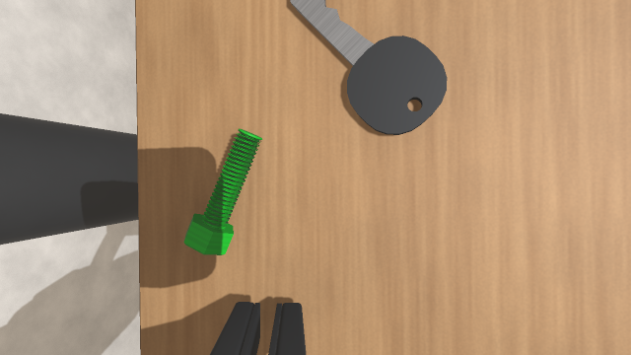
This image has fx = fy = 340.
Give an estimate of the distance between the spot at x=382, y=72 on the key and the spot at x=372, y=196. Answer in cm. 3.5 cm
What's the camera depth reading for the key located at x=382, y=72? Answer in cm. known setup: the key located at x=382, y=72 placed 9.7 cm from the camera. 9.7 cm
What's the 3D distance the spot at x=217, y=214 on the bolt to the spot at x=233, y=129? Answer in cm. 2.8 cm
